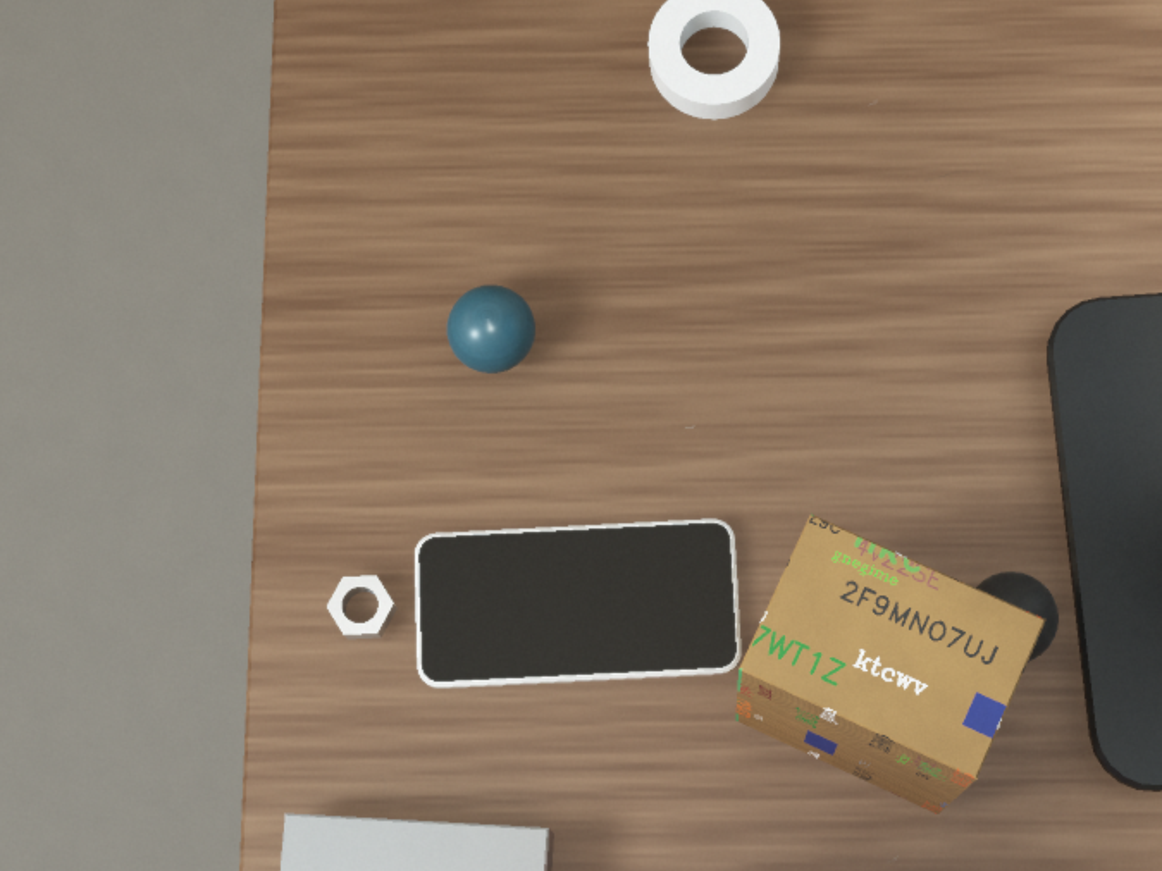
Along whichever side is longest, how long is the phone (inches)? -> 5.5 in.
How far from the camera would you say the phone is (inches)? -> 41.1 in.
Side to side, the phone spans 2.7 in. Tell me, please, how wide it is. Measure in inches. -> 2.7 in.
